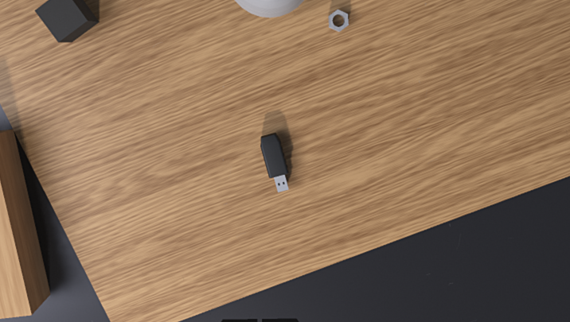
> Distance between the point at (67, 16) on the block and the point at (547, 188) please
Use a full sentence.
A straight line from the point at (67, 16) on the block to the point at (547, 188) would be 14.1 inches long.
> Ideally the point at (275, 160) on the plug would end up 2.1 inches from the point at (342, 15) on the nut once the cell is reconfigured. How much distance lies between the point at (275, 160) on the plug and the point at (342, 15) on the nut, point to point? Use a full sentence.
The distance from the point at (275, 160) on the plug to the point at (342, 15) on the nut is 4.3 inches.
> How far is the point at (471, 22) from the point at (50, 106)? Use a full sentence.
The straight-line distance between the point at (471, 22) and the point at (50, 106) is 11.9 inches.
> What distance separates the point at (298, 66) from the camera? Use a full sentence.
The range from the camera to the point at (298, 66) is 15.5 inches.
